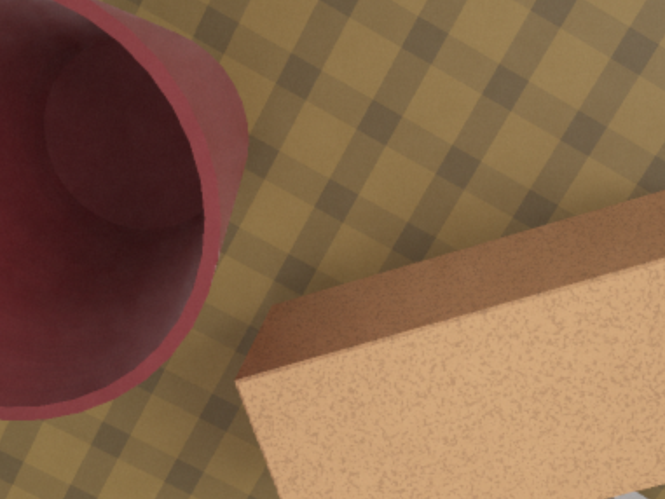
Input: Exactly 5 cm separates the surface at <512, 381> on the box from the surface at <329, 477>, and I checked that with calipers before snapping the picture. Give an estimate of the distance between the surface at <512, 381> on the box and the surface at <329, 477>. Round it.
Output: 5 cm
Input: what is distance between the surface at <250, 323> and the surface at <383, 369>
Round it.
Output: 7 cm
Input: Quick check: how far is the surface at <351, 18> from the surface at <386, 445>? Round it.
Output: 11 cm
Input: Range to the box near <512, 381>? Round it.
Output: 21 cm
